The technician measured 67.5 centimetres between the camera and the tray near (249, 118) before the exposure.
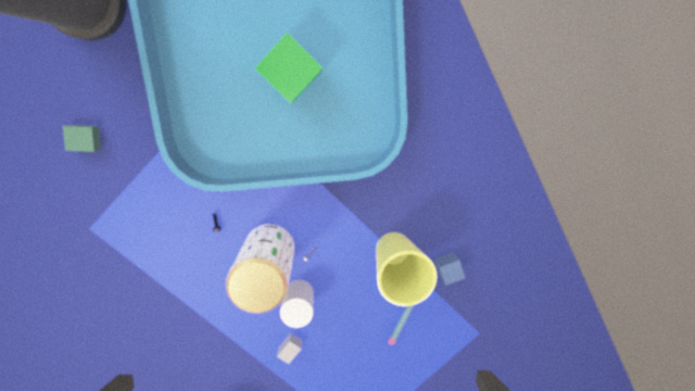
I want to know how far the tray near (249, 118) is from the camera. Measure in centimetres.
67.5 centimeters
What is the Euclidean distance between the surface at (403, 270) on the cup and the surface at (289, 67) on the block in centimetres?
39.8 centimeters
